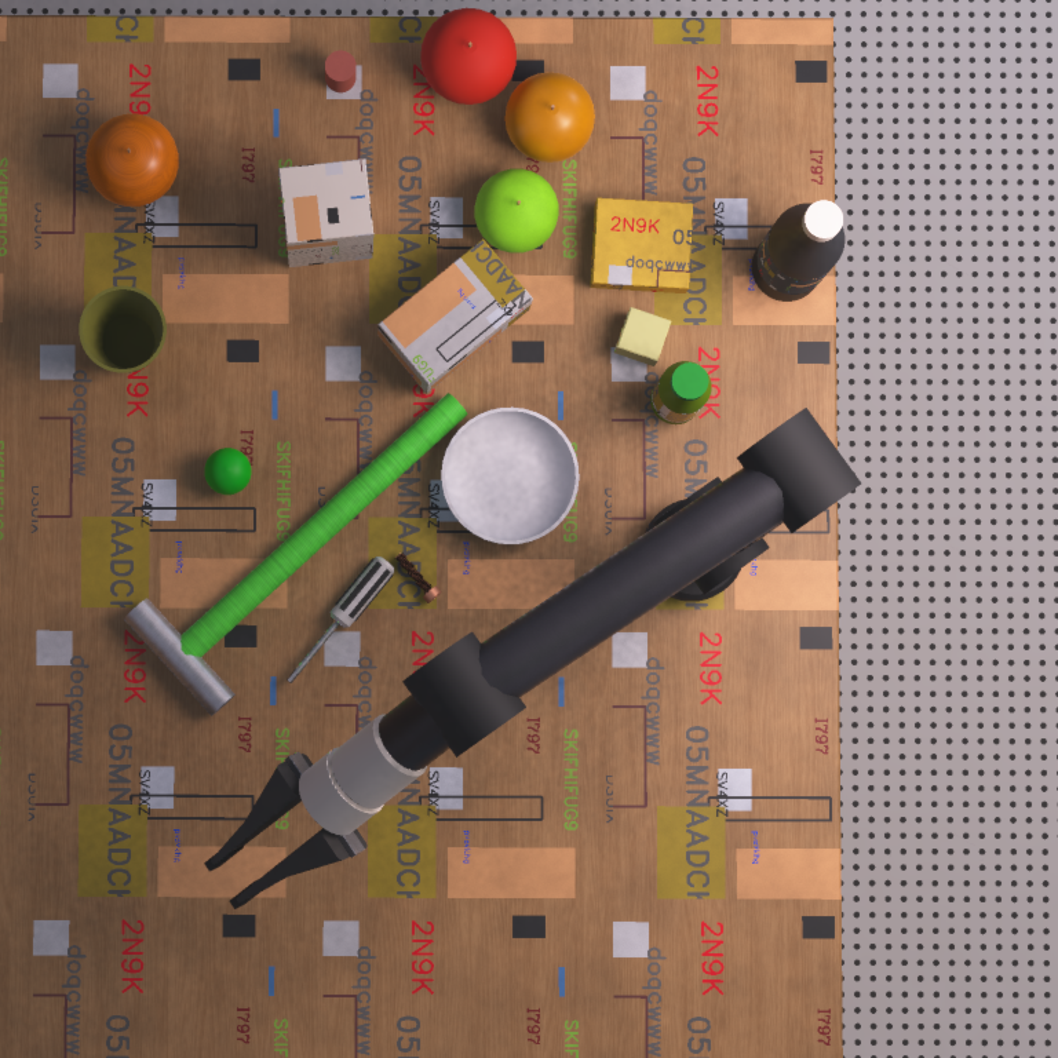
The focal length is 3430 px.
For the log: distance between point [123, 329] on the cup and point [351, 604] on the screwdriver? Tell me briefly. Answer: Around 0.31 meters, point to point.
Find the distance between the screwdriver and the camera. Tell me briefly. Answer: It's roughly 2.88 meters from the lens.
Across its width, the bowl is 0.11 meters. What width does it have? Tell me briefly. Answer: 0.11 meters wide.
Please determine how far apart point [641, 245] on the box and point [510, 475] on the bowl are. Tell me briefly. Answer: I get 0.22 meters.
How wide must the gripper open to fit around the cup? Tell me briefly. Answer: 0.07 meters
